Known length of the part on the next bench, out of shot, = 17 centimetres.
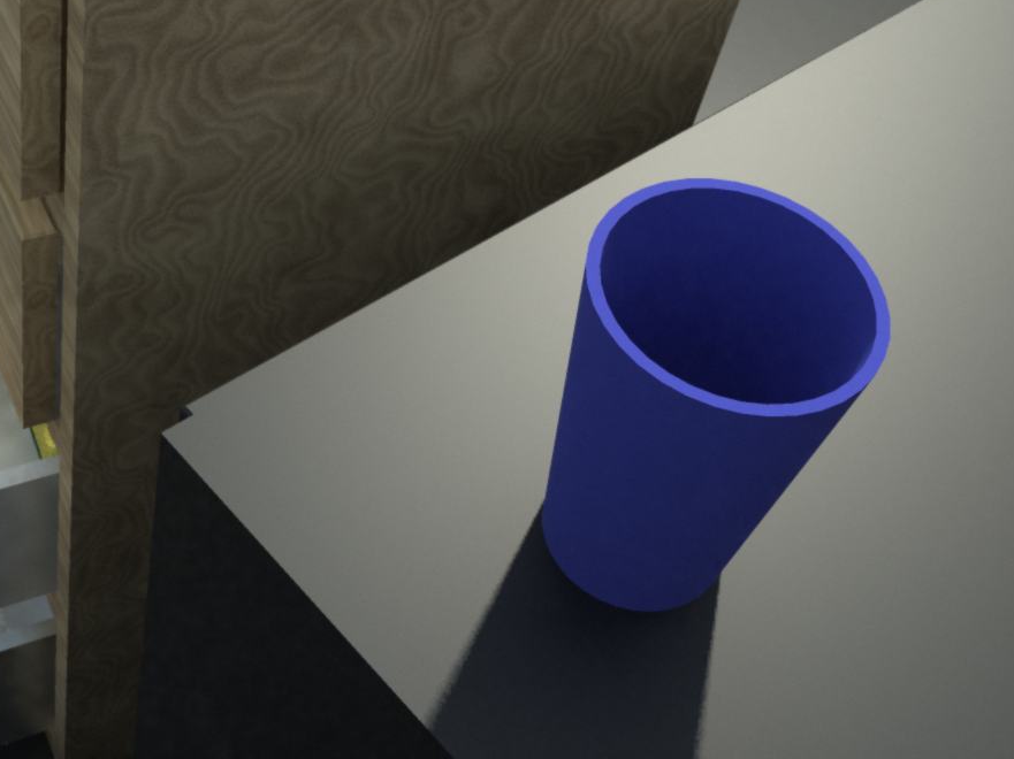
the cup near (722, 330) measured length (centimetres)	10
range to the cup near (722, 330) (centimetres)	43
